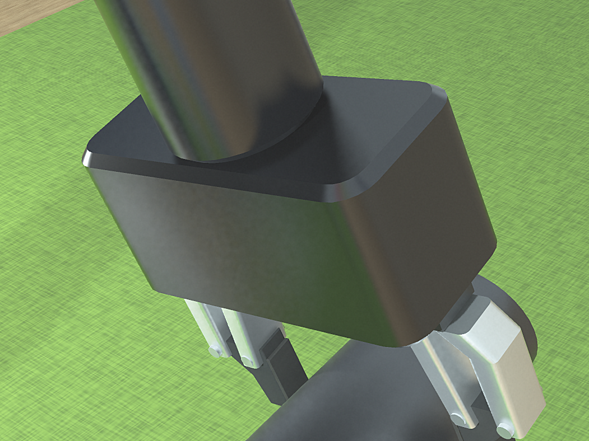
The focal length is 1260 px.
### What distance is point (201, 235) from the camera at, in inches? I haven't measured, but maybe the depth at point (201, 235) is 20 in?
13

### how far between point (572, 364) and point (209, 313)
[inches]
24.4

